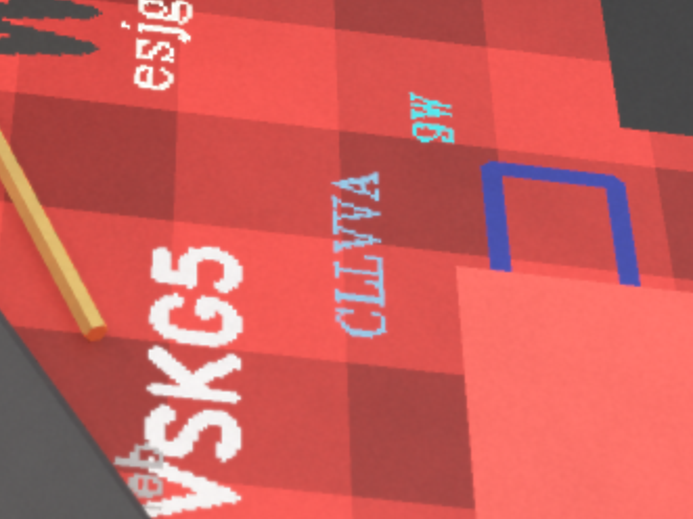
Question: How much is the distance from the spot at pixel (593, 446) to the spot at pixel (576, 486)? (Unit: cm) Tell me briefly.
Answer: Just about 0.7 cm.

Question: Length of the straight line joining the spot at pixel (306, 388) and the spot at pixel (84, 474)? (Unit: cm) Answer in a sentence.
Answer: I'd say 3.9 cm.

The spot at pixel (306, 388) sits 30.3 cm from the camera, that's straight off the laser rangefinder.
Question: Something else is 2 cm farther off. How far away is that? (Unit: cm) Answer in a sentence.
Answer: It works out to 32.3 cm.

